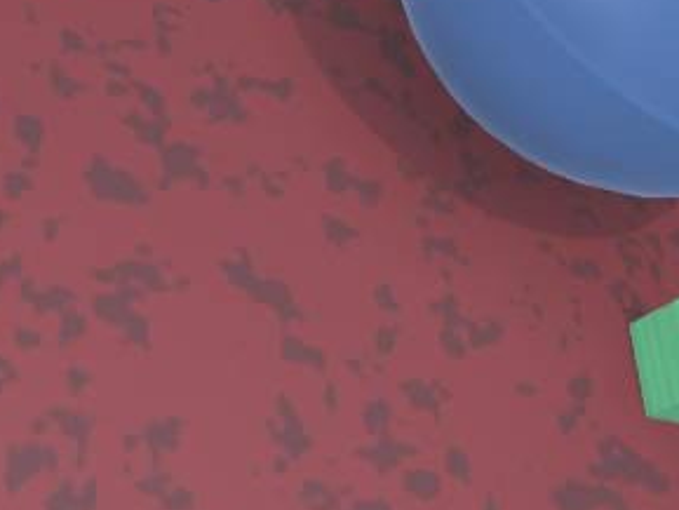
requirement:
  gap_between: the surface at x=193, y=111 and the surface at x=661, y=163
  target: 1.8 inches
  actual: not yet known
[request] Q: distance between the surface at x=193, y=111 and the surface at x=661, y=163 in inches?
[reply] 3.9 inches.
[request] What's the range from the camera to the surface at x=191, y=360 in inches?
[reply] 7.4 inches.
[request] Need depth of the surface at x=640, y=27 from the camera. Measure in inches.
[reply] 11.7 inches.
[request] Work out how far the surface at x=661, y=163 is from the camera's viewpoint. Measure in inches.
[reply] 8.3 inches.
